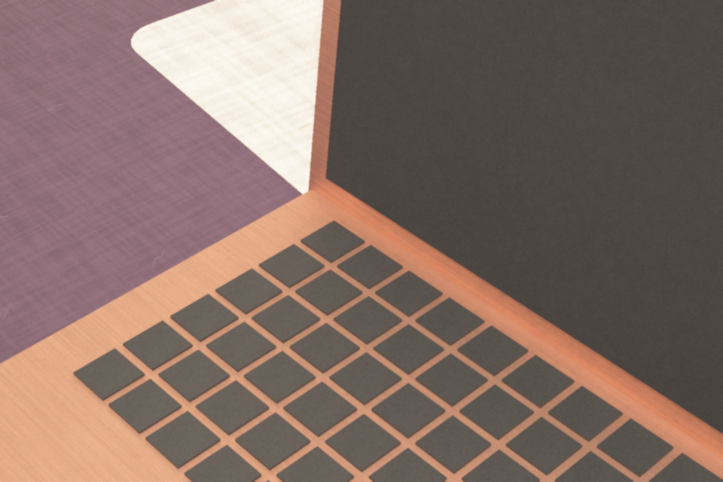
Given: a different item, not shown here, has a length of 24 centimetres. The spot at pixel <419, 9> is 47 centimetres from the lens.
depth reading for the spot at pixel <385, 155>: 51 centimetres.
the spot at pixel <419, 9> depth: 47 centimetres.
